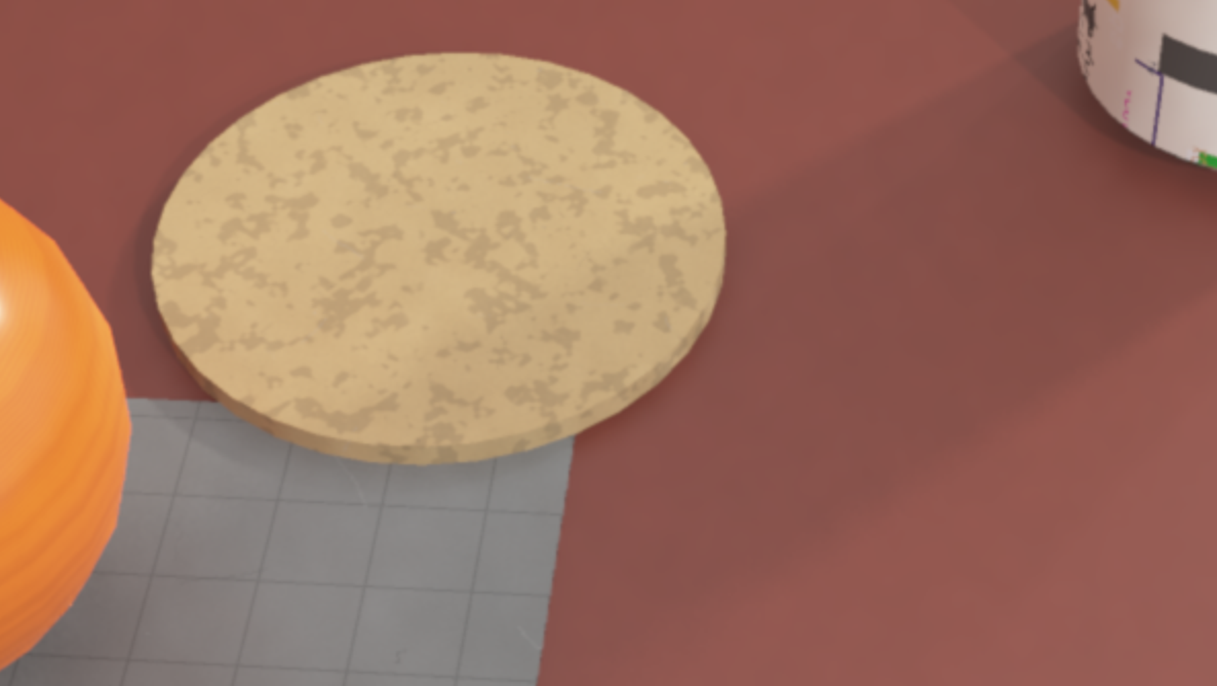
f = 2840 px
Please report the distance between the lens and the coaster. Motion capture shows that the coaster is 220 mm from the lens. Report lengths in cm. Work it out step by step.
Depth ≈ 22.0 cm, as given
No estimate is needed, so the answer is 22.0 cm.
